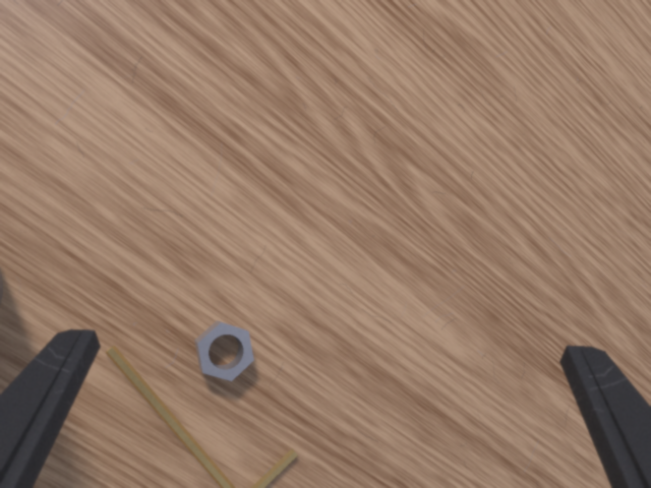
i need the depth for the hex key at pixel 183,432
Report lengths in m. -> Around 0.197 m.
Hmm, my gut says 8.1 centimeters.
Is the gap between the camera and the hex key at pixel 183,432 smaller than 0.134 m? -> No.
